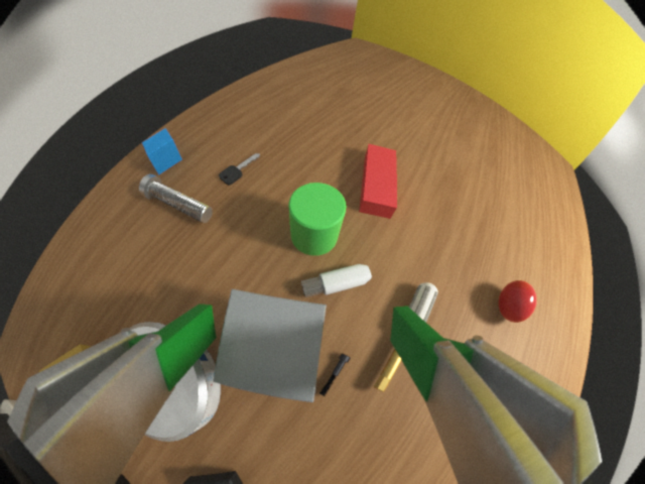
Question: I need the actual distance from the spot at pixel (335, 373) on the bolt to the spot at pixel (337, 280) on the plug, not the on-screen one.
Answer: 6.8 cm

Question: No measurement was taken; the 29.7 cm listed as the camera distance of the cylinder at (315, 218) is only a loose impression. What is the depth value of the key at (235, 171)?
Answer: 22.7 cm

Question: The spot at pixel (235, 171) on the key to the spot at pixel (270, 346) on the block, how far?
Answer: 18 cm

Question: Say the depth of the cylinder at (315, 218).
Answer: 15.9 cm

